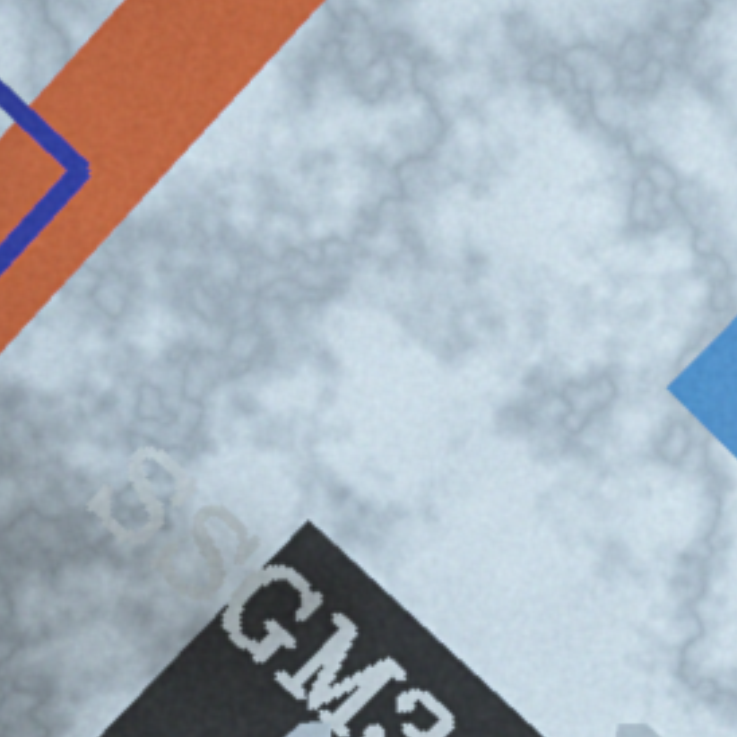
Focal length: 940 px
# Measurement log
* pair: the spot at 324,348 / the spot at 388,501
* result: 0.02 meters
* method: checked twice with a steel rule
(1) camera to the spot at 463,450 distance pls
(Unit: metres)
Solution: 0.113 meters
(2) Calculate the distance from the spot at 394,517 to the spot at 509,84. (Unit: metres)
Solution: 0.053 meters
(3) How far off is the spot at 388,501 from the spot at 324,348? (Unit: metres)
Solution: 0.02 meters
